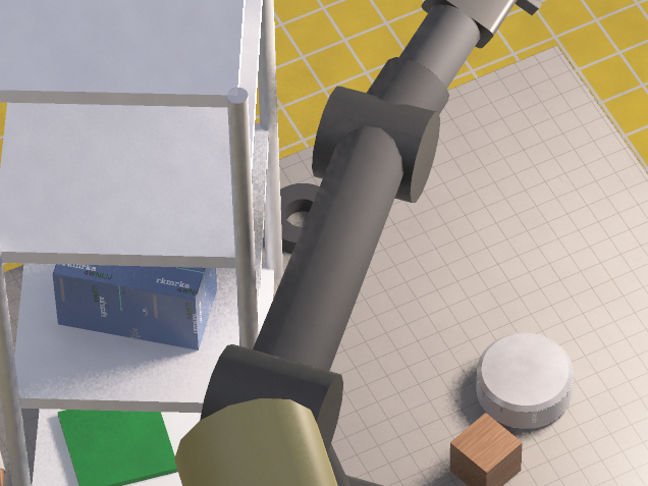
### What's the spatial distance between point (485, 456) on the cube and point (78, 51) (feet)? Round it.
About 2 feet, straight-line.

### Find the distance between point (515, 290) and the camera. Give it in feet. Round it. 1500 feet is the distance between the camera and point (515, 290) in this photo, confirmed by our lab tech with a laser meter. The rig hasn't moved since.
It looks closer to 12 feet, so I'd double-check that 1500 feet.

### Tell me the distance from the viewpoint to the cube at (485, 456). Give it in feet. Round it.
Maybe 12 feet.

